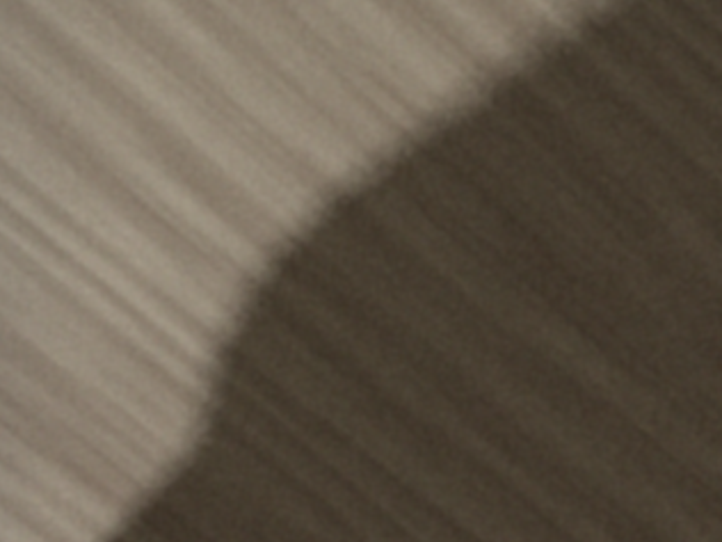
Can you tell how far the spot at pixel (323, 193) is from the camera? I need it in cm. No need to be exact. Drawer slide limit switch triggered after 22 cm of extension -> 11
